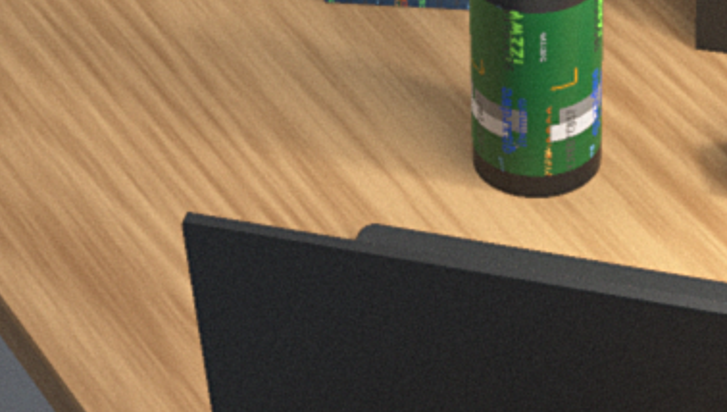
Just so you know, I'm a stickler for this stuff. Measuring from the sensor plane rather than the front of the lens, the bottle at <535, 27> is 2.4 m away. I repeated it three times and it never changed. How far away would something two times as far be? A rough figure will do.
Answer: 4.8 m
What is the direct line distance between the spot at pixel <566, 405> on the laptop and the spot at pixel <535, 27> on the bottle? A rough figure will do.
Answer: 0.4 m
